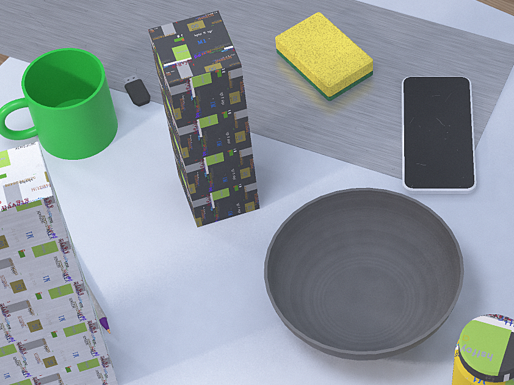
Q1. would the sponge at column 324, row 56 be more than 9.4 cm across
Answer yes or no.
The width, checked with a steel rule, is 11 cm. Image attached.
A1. yes

